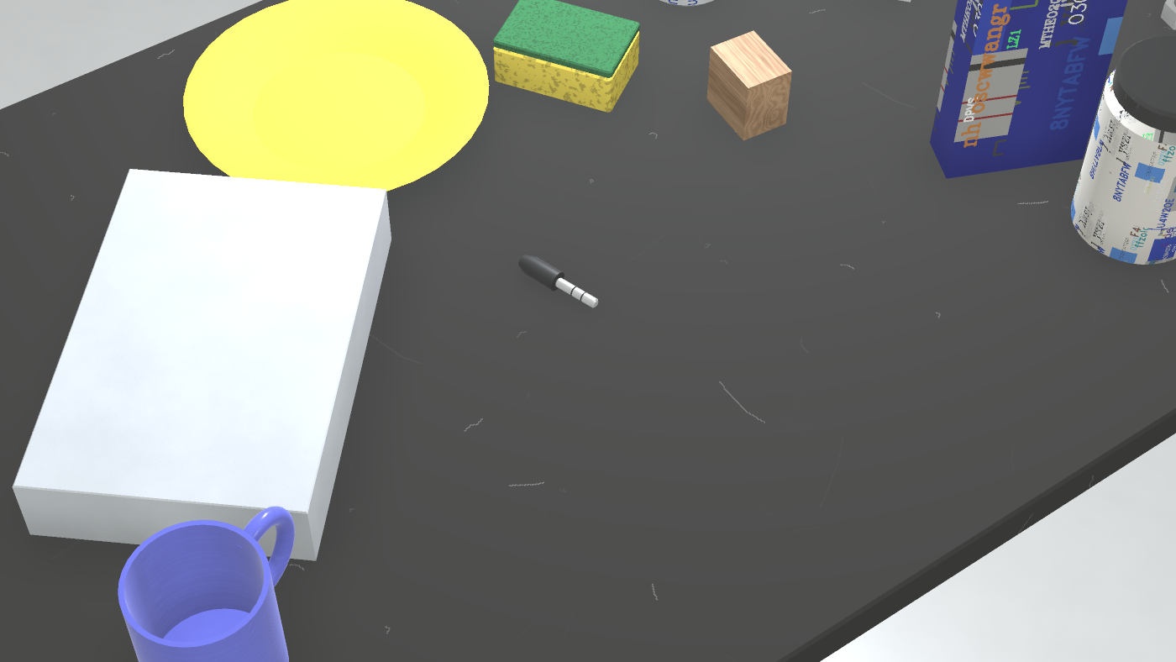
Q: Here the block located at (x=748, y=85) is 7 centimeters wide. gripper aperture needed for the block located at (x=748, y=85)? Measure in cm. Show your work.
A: Real span = 7.0 cm, as given
No estimate is needed, so the answer is 7.0 cm.
